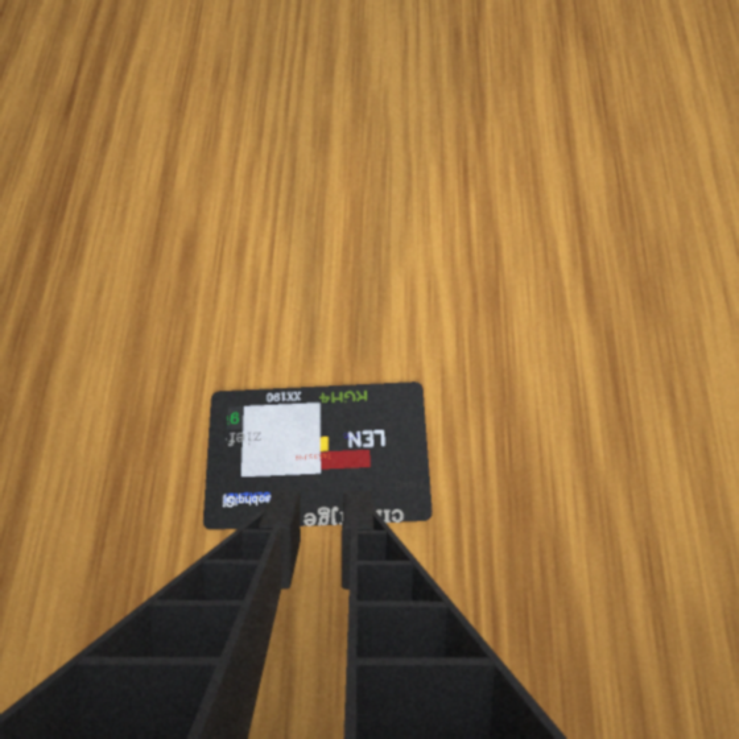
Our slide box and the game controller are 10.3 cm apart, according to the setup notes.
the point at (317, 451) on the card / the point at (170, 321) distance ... 8.6 cm
